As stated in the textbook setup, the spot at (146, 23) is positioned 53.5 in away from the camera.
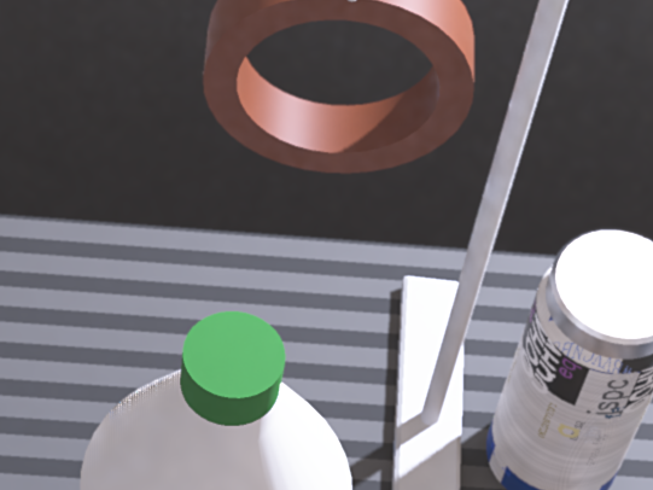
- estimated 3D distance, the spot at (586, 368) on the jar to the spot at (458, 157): 22.6 in
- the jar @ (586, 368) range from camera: 36.1 in
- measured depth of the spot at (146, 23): 53.5 in
